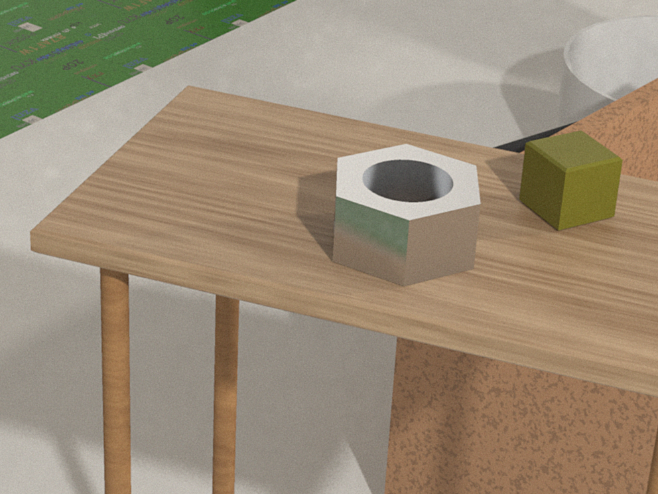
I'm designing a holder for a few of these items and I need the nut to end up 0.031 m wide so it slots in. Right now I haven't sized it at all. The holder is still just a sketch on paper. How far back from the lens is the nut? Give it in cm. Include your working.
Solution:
Real size ~ 3.8 cm
Edges: (334, 211), (478, 219)
Size in pixels = sqrt((478 - 334)**2 + (219 - 211)**2) = 144 px
Focal length ~ 1750 px
Distance = focal length * real size / size in pixels = 1750 * 3.8 / 144 = 46.2 cm
